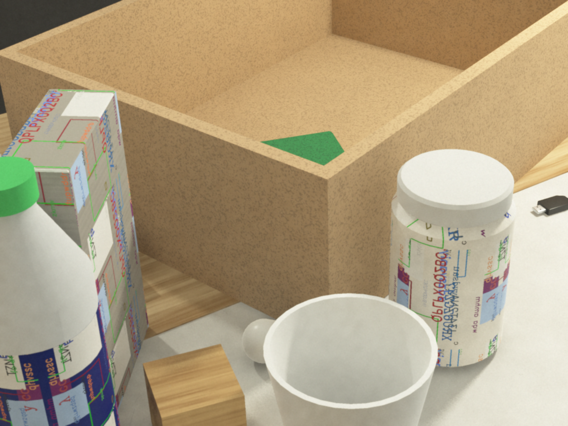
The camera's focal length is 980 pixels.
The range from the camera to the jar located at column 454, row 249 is 21 inches.
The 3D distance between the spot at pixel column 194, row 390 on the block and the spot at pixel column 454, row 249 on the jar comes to 6 inches.
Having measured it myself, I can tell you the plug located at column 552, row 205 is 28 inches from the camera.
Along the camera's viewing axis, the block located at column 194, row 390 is 20 inches out.
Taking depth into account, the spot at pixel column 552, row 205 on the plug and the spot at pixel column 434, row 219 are 9 inches apart.
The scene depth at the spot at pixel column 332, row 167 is 21 inches.
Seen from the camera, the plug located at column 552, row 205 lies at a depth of 28 inches.
